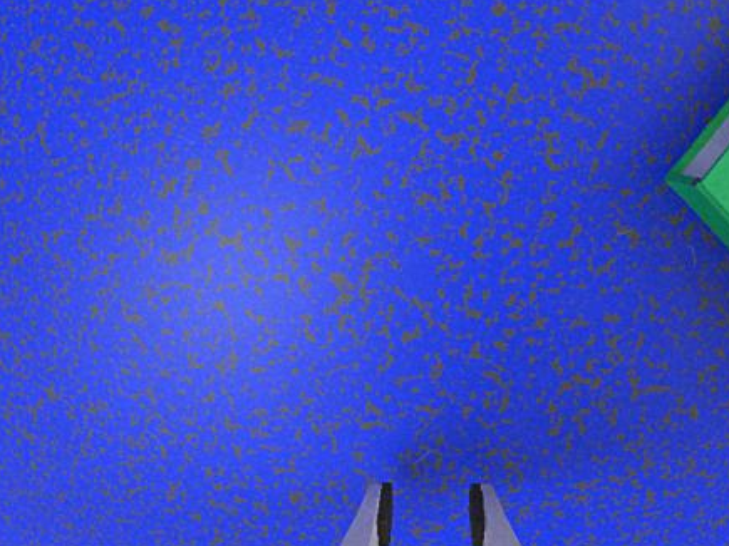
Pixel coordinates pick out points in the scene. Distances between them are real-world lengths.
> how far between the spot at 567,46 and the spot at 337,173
5.2 centimeters.
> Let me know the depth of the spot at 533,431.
11 centimeters.
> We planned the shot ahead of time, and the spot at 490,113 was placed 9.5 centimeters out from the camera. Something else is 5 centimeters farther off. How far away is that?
14.5 centimeters.
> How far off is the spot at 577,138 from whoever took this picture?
9.3 centimeters.
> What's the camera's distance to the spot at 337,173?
10.3 centimeters.
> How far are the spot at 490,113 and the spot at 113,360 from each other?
10.8 centimeters.
